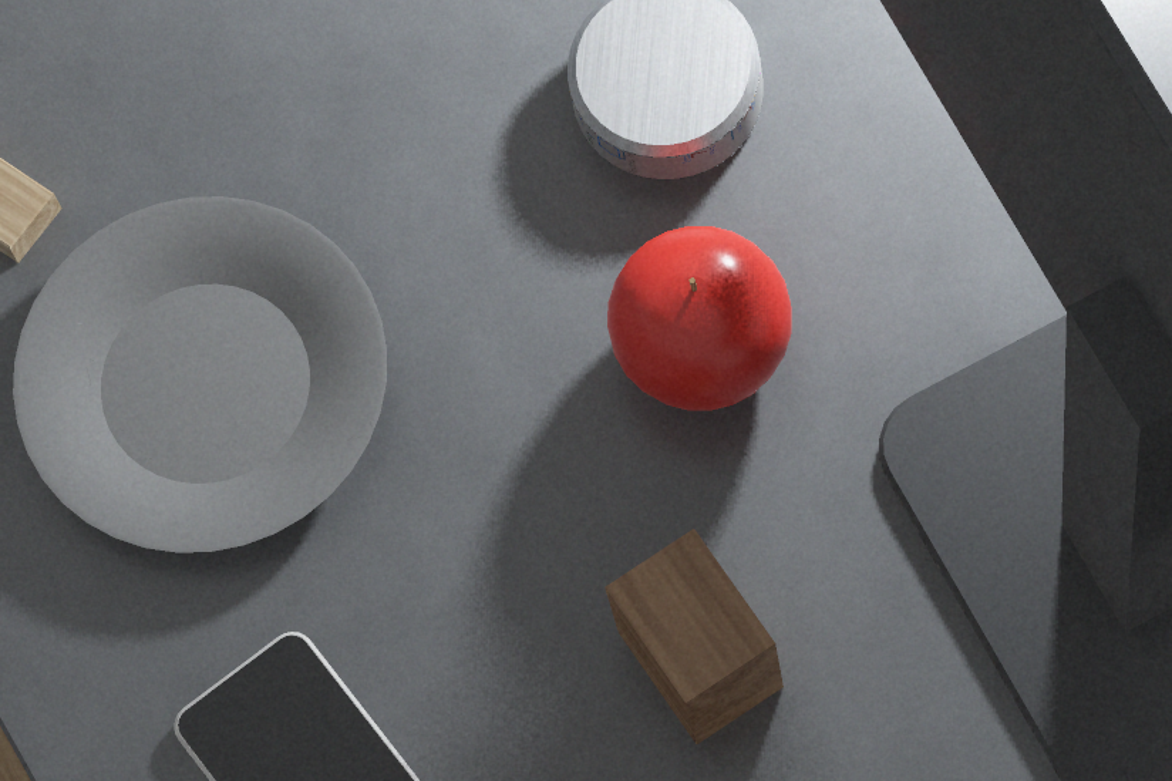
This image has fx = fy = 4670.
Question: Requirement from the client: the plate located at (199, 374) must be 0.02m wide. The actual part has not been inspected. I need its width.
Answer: 0.16m.

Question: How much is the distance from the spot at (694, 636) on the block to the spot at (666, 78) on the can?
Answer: 0.27m.

